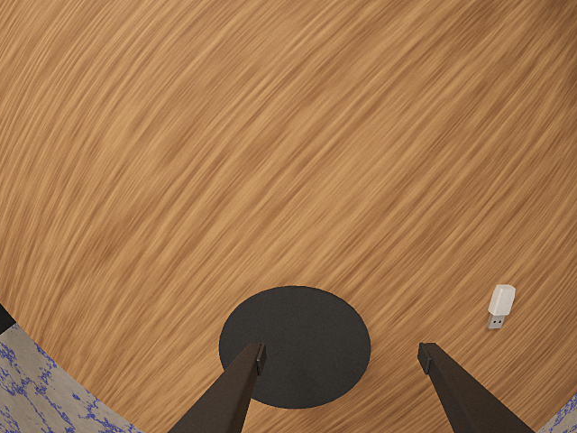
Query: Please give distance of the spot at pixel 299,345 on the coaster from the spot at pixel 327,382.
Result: 1.5 inches
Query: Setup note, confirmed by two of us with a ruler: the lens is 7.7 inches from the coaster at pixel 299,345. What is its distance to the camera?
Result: 7.7 inches
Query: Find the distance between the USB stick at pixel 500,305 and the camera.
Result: 7.2 inches
